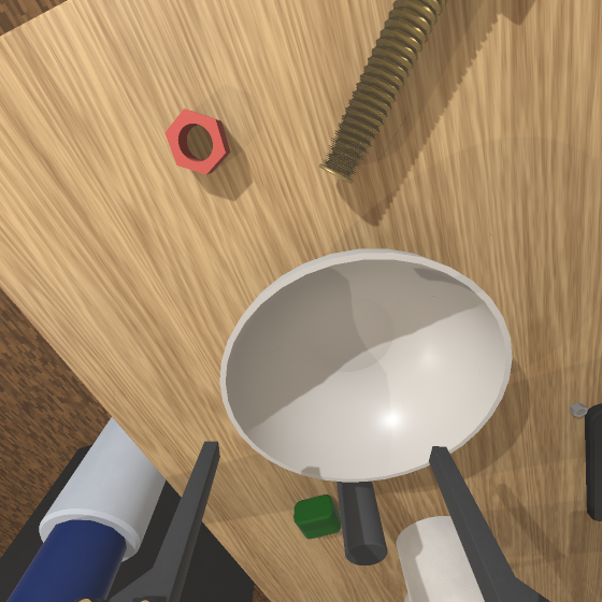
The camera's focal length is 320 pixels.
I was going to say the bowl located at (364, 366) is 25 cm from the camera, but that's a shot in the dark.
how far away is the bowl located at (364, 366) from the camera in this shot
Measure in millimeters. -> 229
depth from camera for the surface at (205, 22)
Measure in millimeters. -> 146
